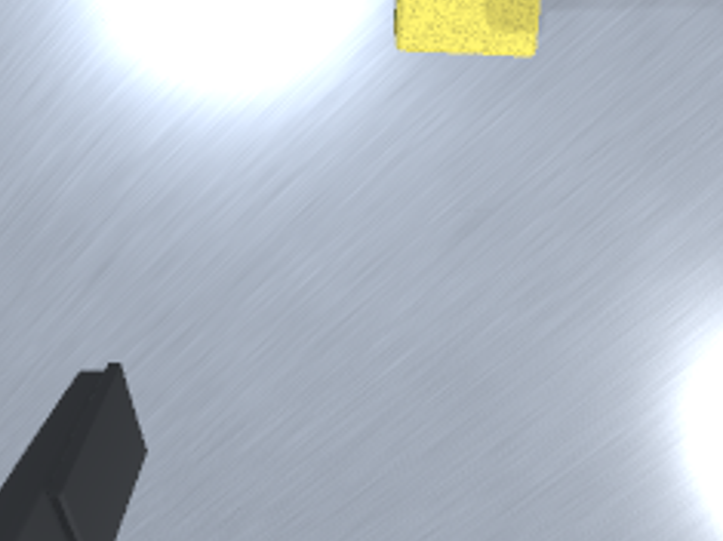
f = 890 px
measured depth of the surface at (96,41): 39.8 centimetres
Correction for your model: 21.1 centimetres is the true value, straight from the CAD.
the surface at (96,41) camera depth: 21.1 centimetres
